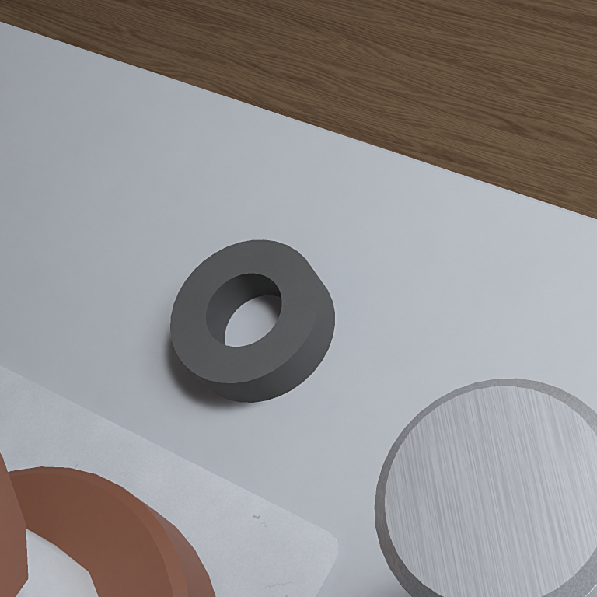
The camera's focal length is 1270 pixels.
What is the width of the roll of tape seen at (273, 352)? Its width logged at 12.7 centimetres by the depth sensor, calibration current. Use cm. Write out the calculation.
True size = 12.7 cm (as stated)
No estimate is needed, so the answer is 12.7 cm.
